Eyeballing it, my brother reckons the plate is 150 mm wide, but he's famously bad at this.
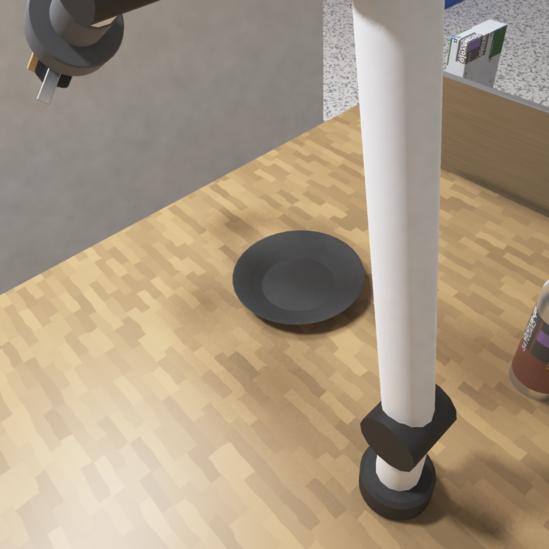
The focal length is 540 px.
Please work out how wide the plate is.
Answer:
The width of the plate is 172 mm.
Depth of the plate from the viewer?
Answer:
Seen from the camera, the plate lies at a depth of 734 mm.
